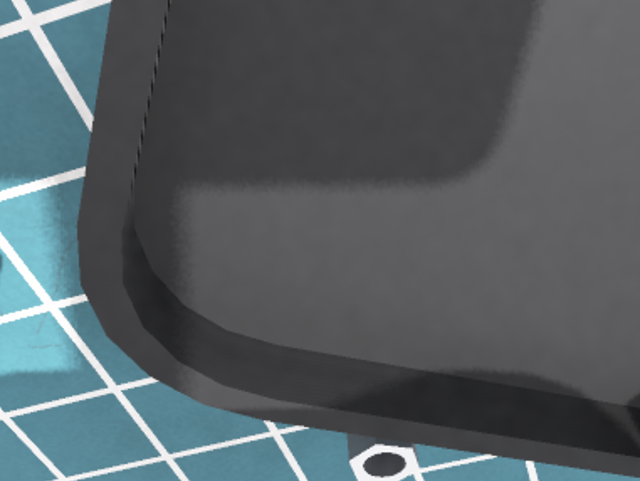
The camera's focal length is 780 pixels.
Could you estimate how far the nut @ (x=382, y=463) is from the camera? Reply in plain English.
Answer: It's about 4.9 in away.
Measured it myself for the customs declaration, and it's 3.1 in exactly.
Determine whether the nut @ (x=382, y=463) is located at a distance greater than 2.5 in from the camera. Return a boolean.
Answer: True
